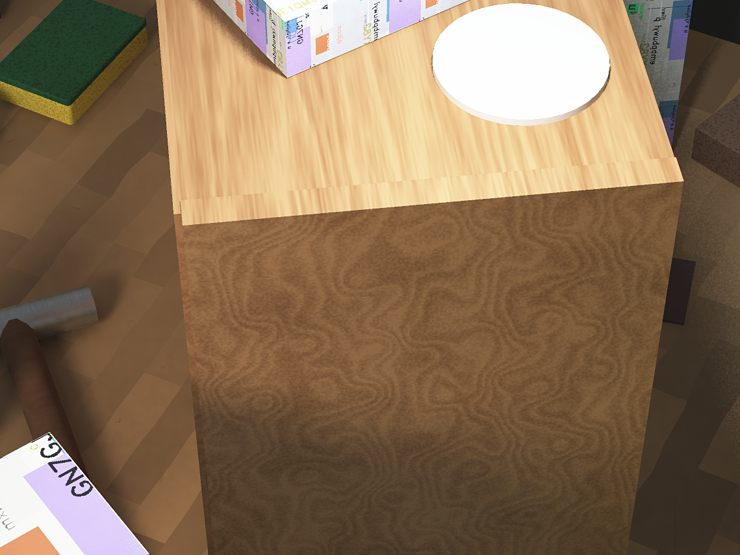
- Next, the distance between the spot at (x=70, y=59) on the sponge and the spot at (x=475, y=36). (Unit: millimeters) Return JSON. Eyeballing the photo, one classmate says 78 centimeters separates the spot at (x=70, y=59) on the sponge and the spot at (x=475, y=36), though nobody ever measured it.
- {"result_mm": 602}
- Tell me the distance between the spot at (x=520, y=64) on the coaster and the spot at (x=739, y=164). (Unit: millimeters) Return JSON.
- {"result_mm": 512}
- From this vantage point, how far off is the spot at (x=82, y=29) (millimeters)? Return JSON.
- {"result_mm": 1548}
